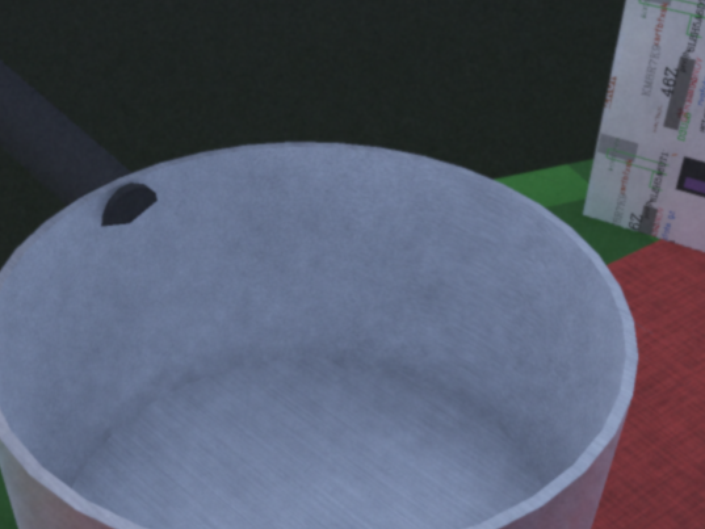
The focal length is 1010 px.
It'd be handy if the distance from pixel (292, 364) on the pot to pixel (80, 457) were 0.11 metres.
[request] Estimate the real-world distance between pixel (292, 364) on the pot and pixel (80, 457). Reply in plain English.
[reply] roughly 0.086 metres
